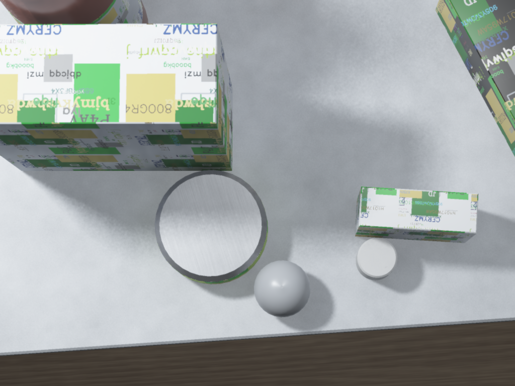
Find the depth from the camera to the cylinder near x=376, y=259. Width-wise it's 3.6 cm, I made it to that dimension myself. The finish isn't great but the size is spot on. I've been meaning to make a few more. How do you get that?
Physical size = 3.6 cm (your figure)
Edges: (359, 248), (393, 270)
Size in the image = √((393 - 359)² + (270 - 248)²) = 40 px
Focal length ≈ 1320 px
Distance from the camera = focal length · physical size / size in the image = 1320 · 3.6 / 40 = 118.8 cm
